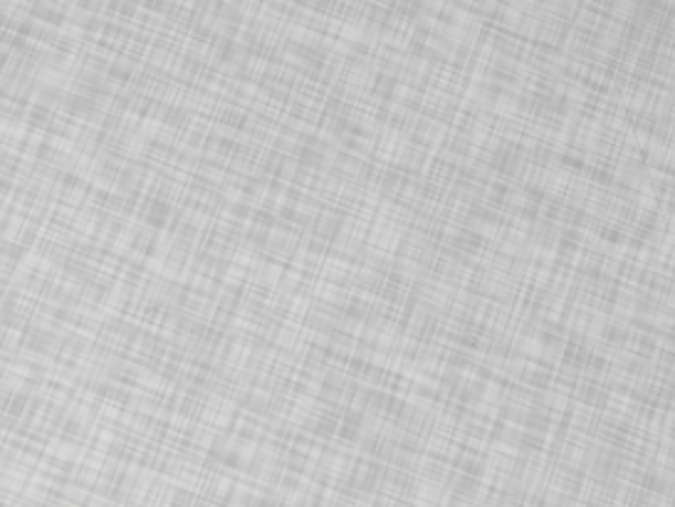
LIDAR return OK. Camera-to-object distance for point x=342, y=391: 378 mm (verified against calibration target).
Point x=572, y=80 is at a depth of 398 mm.
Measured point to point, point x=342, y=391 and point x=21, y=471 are 105 mm apart.
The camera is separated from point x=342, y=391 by 378 mm.
